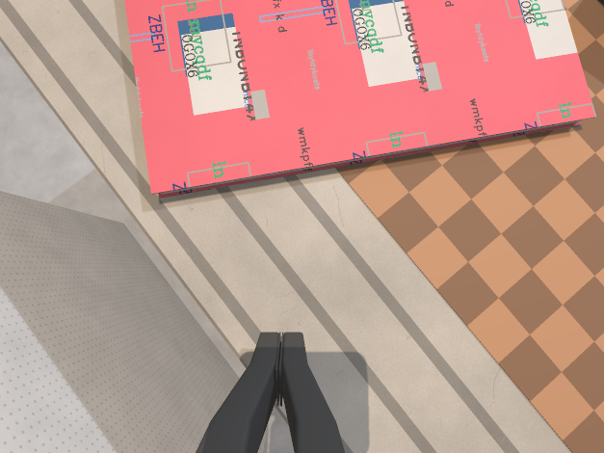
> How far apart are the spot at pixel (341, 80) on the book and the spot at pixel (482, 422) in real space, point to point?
~0.177 metres
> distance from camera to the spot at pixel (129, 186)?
~0.172 metres
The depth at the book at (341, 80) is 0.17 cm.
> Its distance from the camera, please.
I think there's been a mix-up: it looks like 0.17 metres, not 0.17 cm.
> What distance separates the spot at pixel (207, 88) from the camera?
~0.167 metres
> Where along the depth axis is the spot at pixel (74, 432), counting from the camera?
~0.328 metres
